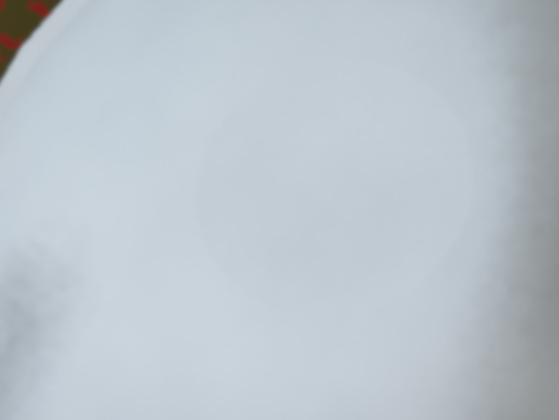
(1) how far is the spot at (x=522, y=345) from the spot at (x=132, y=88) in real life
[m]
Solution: ~0.111 meters
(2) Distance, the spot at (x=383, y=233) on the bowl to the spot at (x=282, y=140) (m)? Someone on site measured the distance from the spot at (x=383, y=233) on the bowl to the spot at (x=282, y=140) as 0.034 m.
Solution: 0.034 meters
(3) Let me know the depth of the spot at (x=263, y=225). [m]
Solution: ~0.226 meters
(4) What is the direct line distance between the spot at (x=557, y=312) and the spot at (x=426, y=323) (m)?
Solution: ~0.03 meters
